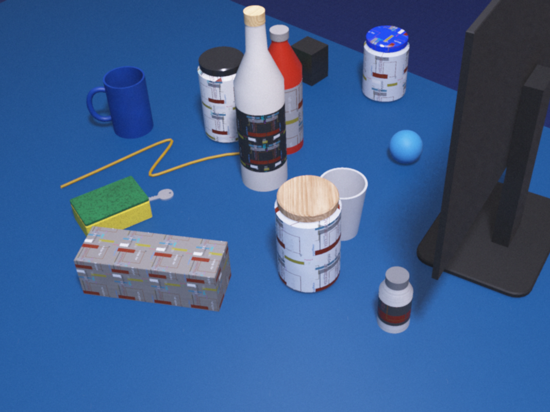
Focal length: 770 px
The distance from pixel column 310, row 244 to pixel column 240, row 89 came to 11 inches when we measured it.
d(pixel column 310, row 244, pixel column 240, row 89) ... 11 inches
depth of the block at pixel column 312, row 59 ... 58.2 inches
